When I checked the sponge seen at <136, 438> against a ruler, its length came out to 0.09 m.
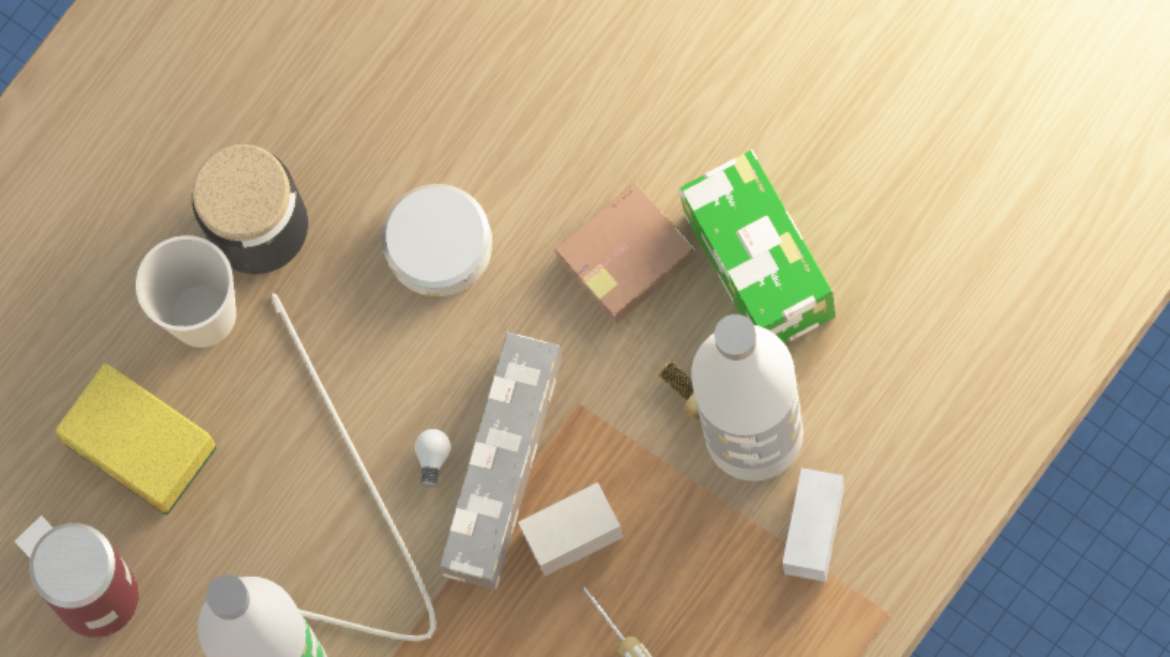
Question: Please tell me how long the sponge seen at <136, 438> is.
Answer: 0.09 m

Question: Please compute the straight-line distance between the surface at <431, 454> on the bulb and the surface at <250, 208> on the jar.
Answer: 0.19 m

